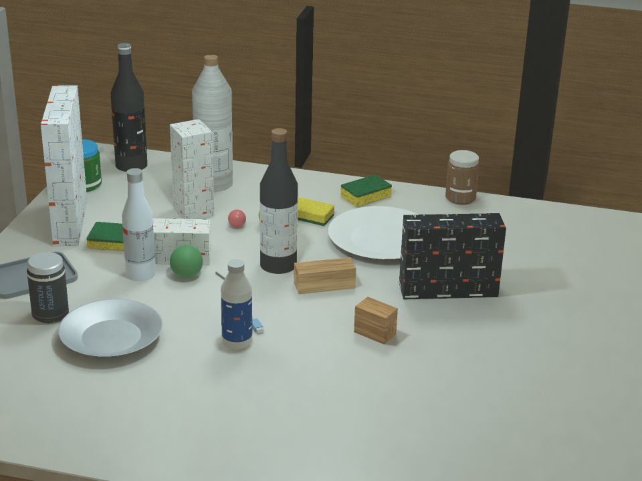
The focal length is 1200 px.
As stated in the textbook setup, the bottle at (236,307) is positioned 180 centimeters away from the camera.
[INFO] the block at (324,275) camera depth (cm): 197
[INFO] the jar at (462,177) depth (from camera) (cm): 223
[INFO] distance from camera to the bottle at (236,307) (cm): 180
